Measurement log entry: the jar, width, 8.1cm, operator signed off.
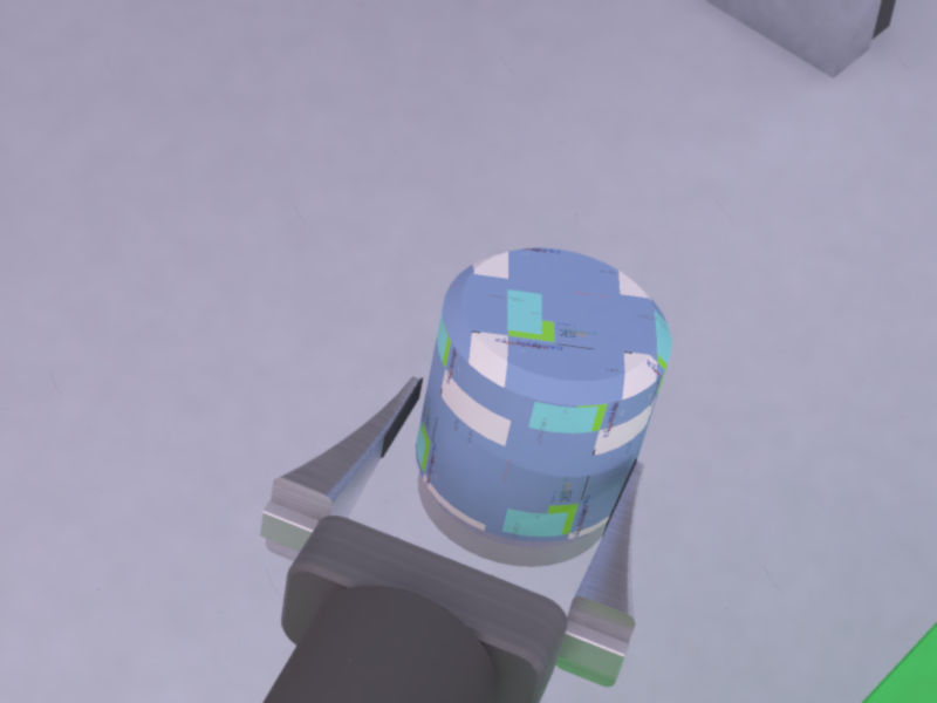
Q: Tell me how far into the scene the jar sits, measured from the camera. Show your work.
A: True size ≈ 8.1 cm (from the question)
Endpoints: (430, 374), (643, 440)
Size in the image = √((643 − 430)² + (440 − 374)²) = 223 px
Focal length ≈ 1770 px
Depth = focal length × true size ÷ size in the image = 1770 × 8.1 ÷ 223 = 64.3 cm
